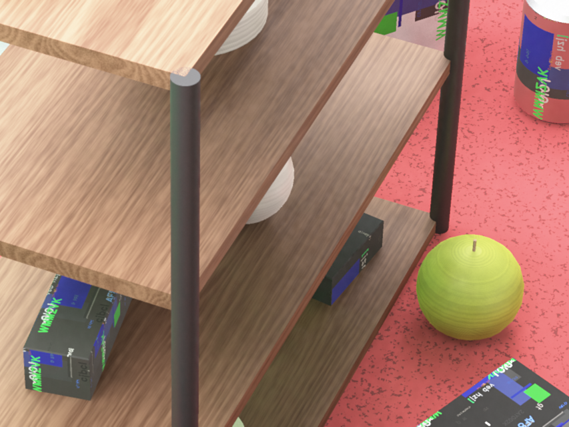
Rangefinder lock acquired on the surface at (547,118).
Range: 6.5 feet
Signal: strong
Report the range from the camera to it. 6.5 feet
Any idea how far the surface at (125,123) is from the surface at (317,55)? 0.4 feet
